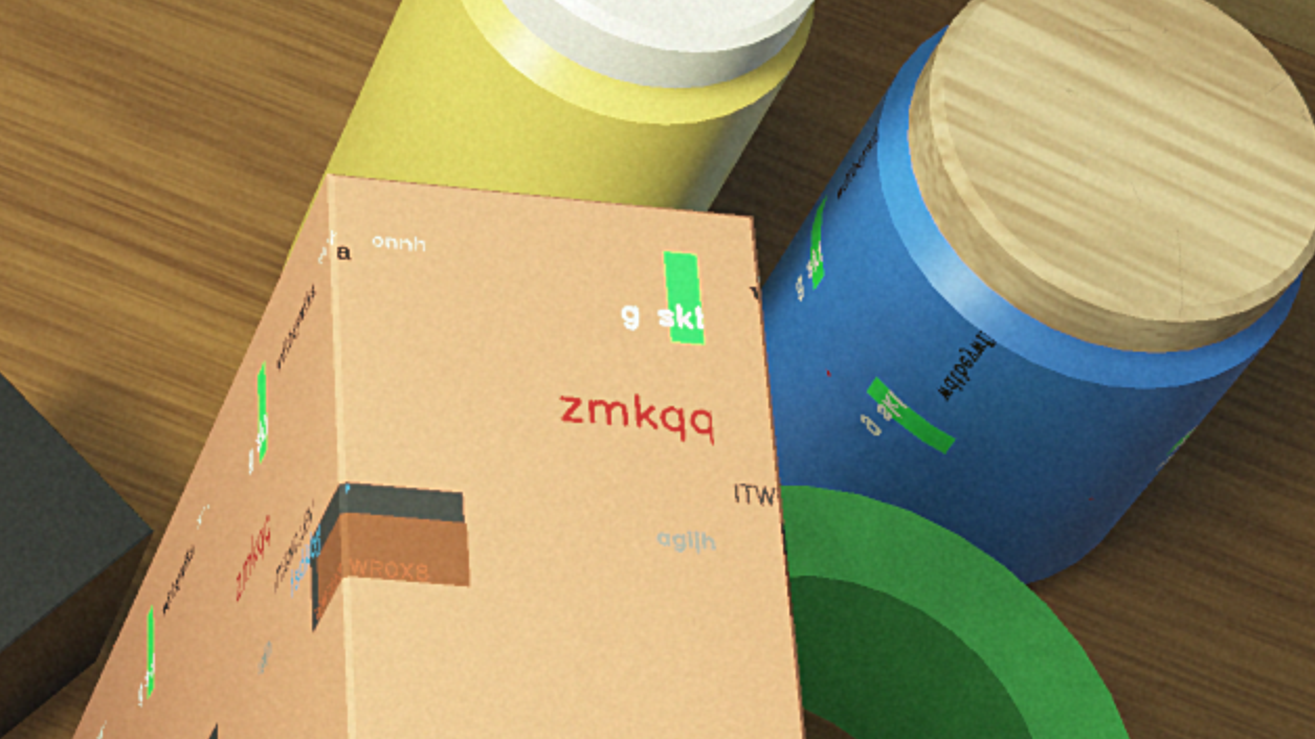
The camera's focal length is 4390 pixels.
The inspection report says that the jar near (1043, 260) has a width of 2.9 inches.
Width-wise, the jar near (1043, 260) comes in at 2.9 inches.
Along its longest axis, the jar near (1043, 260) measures 4.1 inches.
